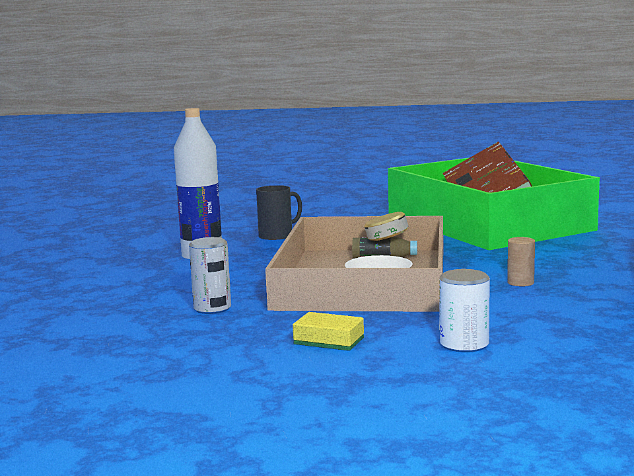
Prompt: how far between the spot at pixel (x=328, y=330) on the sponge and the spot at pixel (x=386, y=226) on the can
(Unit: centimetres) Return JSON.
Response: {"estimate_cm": 46}

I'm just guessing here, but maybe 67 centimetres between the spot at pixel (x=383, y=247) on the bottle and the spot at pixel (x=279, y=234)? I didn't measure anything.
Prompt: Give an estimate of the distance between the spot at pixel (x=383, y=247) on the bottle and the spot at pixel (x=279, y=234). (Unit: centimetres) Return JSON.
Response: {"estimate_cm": 31.4}

